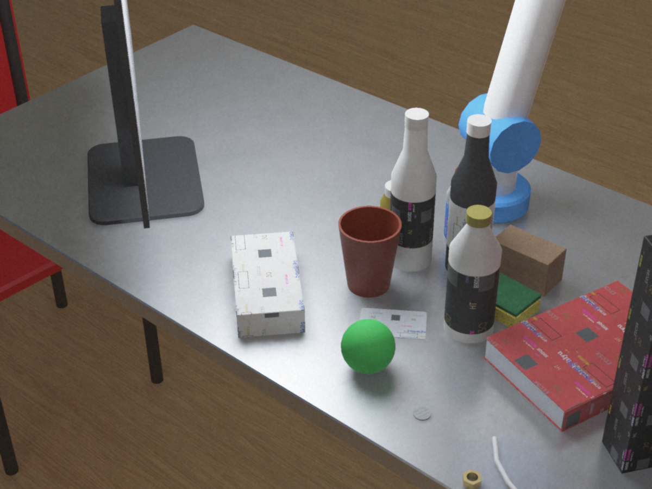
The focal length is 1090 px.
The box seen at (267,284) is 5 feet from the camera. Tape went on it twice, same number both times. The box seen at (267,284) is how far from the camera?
5 feet
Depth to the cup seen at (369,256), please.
4.9 feet
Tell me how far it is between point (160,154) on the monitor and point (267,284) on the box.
1.5 feet
